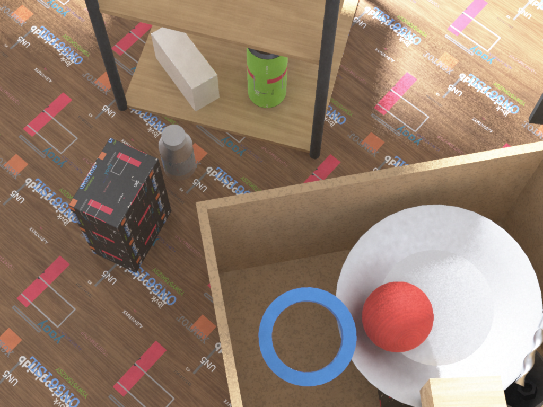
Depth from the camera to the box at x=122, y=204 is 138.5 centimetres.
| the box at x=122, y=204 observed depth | 138.5 centimetres |
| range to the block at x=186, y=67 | 162.4 centimetres |
